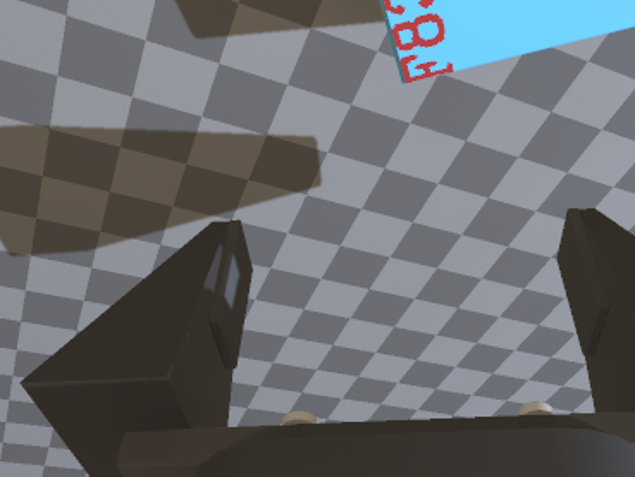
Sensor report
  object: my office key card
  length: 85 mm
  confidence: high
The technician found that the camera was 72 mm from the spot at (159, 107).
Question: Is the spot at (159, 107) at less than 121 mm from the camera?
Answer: Yes

